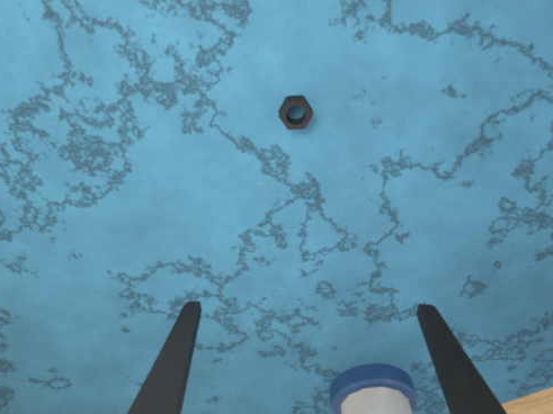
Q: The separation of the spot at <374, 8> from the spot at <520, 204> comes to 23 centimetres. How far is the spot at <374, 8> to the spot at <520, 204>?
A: 23 centimetres
